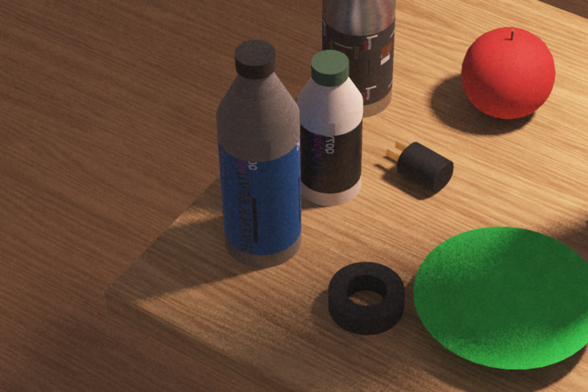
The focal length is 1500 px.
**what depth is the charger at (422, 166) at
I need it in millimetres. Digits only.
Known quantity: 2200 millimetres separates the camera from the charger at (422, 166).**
2200

